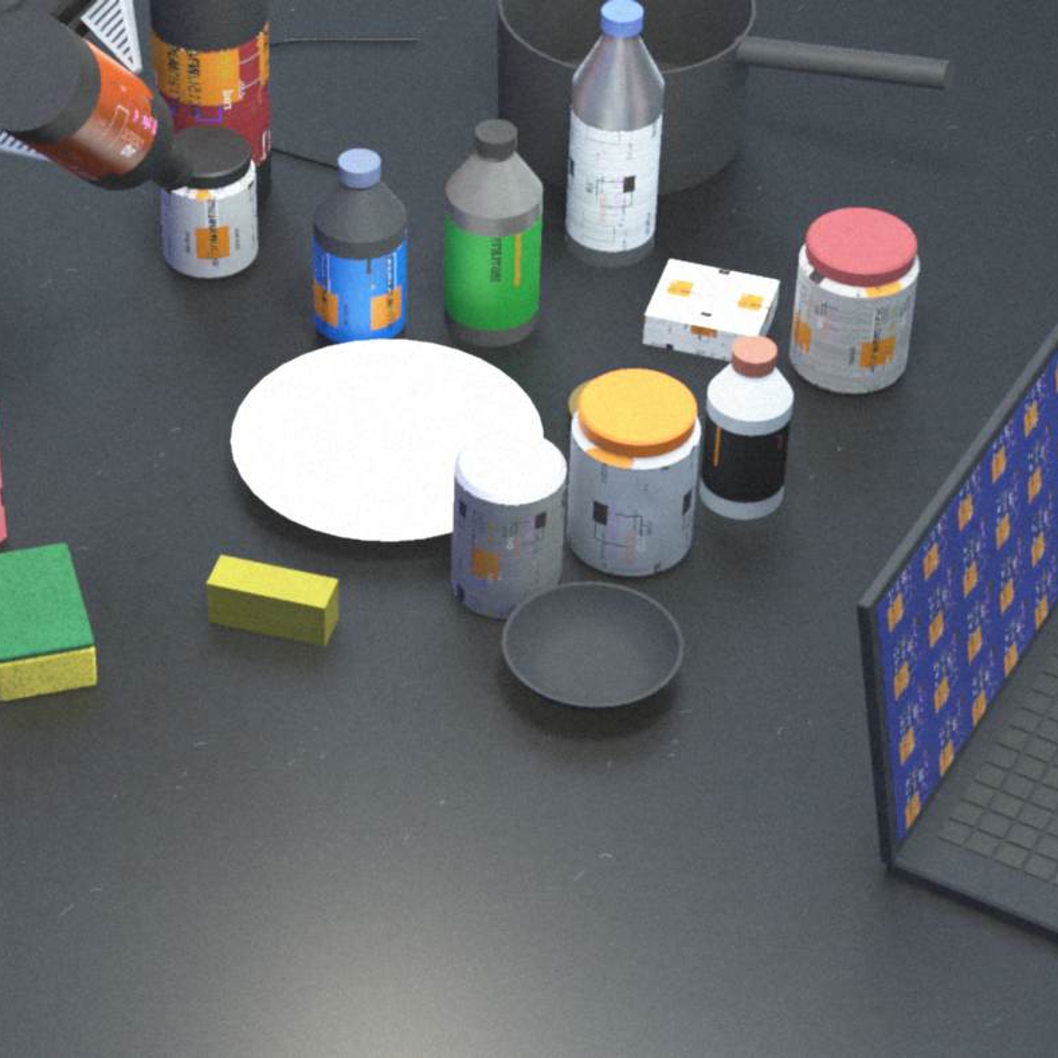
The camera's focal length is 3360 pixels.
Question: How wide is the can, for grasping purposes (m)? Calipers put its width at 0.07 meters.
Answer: That's given as 0.07 meters.

